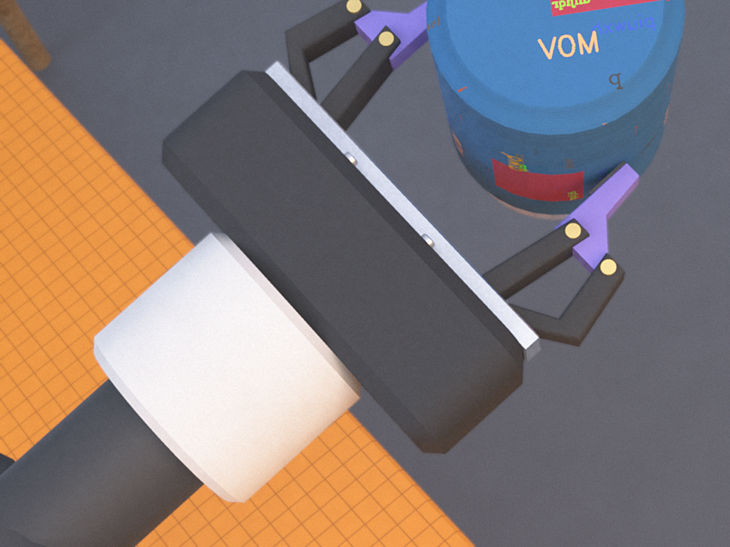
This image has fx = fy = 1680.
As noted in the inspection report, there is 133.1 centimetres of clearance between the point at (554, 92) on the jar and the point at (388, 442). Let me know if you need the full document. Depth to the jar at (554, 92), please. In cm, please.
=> about 55.1 centimetres
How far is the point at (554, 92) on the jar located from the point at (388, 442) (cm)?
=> 133.1 centimetres
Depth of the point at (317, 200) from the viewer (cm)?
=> about 59.4 centimetres
